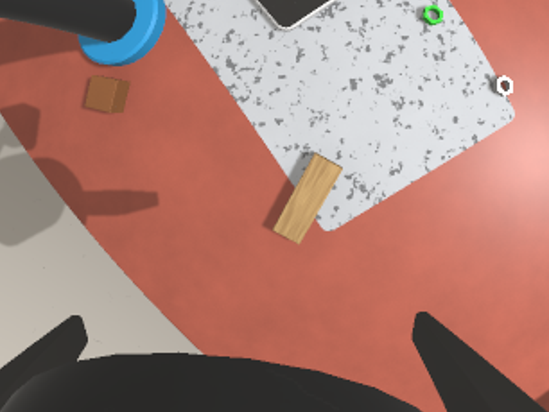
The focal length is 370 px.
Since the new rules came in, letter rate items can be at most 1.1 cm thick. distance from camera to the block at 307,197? approximately 30.4 cm
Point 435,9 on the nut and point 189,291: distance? approximately 35.1 cm
